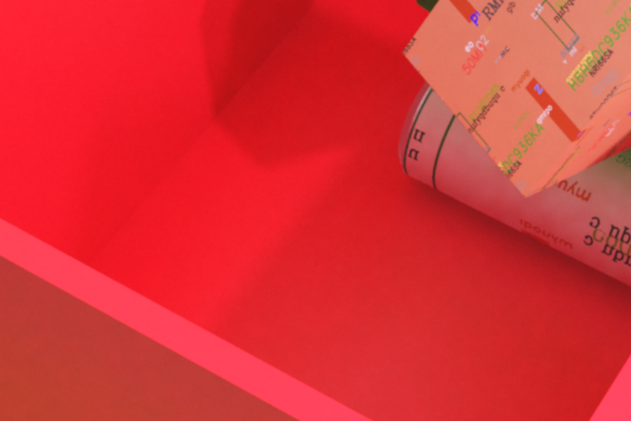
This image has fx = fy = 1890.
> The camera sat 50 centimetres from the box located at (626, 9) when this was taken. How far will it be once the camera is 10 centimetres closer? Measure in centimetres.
40 centimetres
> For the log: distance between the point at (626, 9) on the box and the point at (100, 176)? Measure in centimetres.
25 centimetres
